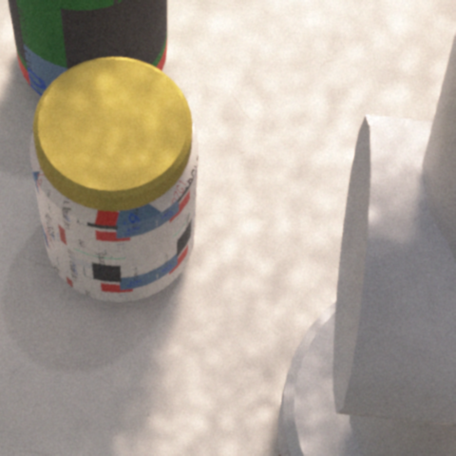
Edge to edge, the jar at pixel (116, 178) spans 0.06 metres.
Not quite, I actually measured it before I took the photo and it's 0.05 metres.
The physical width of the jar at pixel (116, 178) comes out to 0.05 metres.
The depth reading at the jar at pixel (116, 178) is 0.43 metres.
